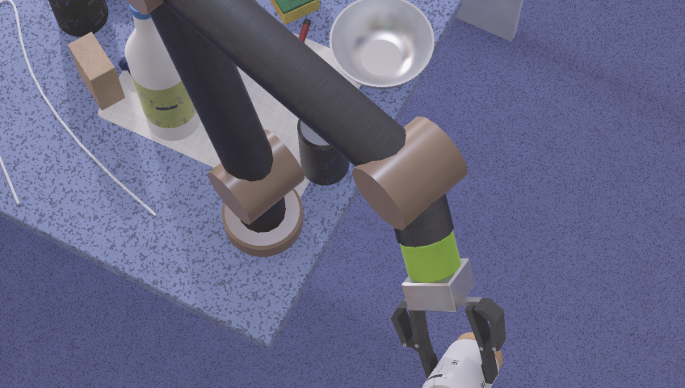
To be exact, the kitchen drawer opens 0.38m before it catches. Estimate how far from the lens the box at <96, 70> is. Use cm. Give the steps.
Real size: about 4.5 cm
Edges: (83, 79), (111, 62)
Size in pixels = sqrt((111 - 83)^2 + (79 - 62)^2) = 33 px
Focal length: about 1310 px
Distance from the camera = focal length * real size / size in pixels = 1310 * 4.5 / 33 = 178.6 cm
